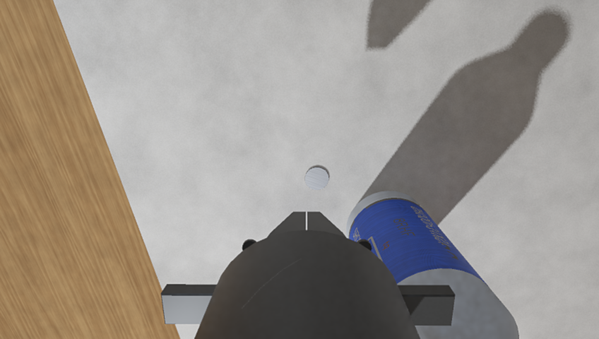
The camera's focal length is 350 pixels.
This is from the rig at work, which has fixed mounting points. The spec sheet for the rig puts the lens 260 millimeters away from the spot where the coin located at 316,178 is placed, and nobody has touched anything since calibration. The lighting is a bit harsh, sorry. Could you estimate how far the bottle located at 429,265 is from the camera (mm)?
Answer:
171
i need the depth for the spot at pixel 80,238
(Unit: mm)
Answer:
943
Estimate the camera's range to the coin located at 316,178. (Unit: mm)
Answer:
260
